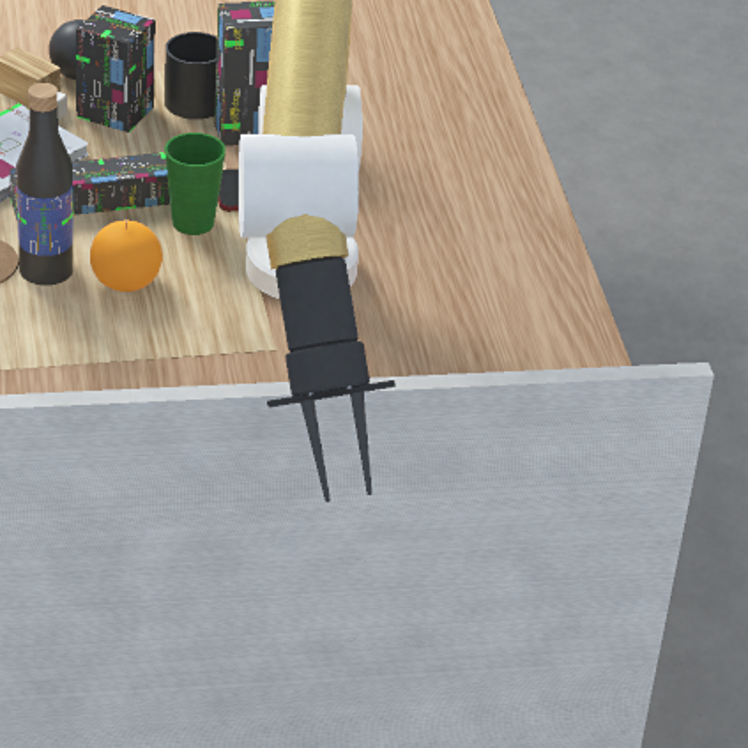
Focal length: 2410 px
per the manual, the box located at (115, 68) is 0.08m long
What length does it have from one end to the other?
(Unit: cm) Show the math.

True size = 8.0 cm (your figure)
So the length is 8.0 cm.
